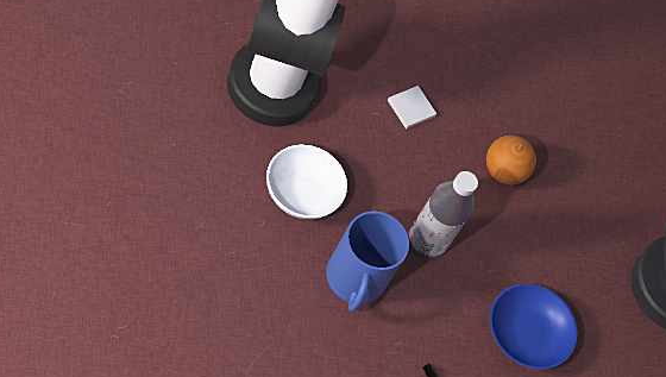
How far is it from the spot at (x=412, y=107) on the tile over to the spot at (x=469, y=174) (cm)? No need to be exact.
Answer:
Approx. 27 centimetres.
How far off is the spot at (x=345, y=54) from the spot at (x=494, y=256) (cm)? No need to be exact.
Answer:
Approx. 38 centimetres.
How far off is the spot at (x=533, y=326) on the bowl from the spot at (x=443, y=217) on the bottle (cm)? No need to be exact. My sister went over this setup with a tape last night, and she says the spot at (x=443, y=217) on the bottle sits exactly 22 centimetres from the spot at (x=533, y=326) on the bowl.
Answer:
22 centimetres.
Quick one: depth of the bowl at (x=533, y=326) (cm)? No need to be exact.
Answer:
Approx. 221 centimetres.
